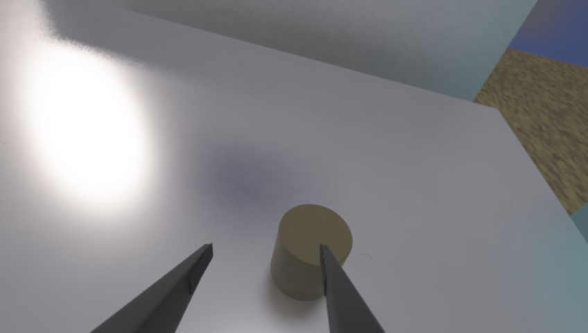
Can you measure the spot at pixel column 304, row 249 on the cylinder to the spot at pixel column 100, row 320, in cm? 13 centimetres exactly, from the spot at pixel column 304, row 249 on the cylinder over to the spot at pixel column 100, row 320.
13 cm
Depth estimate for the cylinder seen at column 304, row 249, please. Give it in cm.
around 18.2 cm
